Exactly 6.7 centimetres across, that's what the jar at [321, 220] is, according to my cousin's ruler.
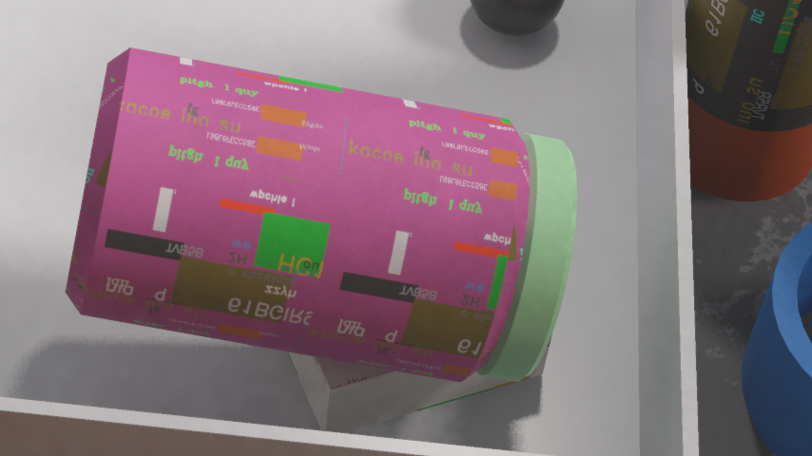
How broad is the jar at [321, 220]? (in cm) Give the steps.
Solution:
Physical size = 6.7 cm (as stated)
No estimate is needed, so the answer is 6.7 cm.
